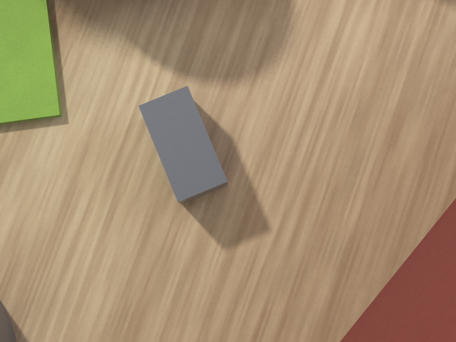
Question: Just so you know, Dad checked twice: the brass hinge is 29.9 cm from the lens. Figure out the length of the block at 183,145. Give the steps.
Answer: Depth ≈ 26.5 cm
Edge pixels: (163, 96), (204, 195)
Apparent size = √((204 − 163)² + (195 − 96)²) = 107 px
Focal length ≈ 670 px
True size = depth × apparent size / focal length = 26.5 × 107 / 670 = 4.2 cm
